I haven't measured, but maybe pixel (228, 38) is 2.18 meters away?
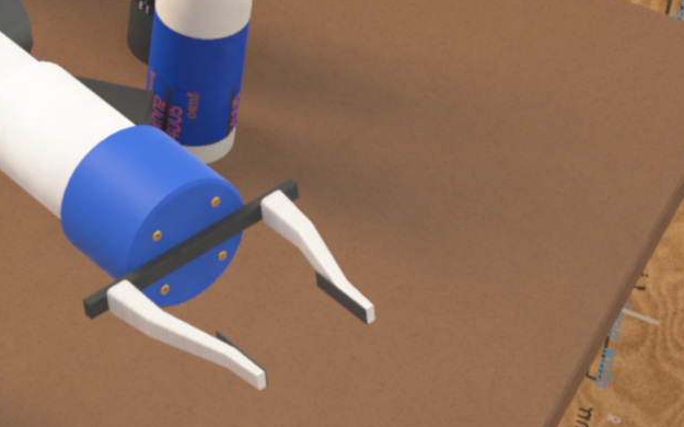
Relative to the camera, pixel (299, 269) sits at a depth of 2.29 meters.
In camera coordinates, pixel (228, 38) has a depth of 2.29 meters.
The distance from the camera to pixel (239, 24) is 2.29 meters.
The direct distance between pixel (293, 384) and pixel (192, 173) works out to 0.48 meters.
